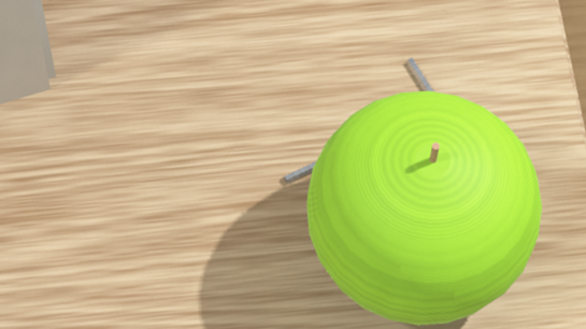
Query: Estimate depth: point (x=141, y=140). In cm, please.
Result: 70.1 cm
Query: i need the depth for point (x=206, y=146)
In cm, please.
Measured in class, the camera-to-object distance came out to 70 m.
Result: Roughly 70 cm. The 70 m figure must have the wrong number or unit.
